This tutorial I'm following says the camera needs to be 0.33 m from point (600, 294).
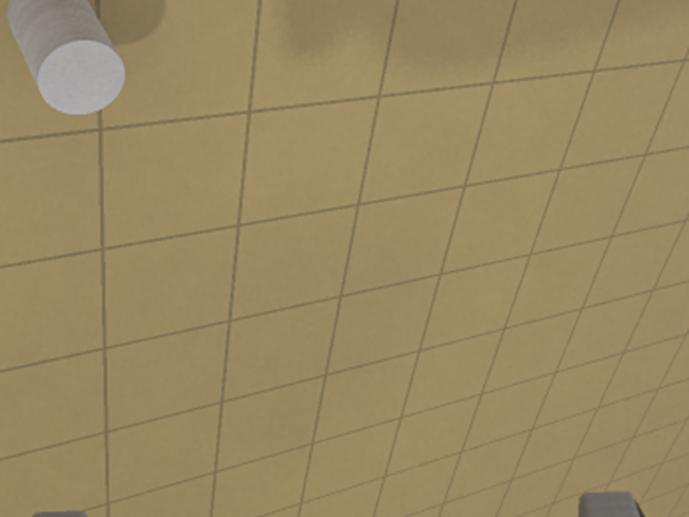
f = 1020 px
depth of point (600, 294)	0.42 m
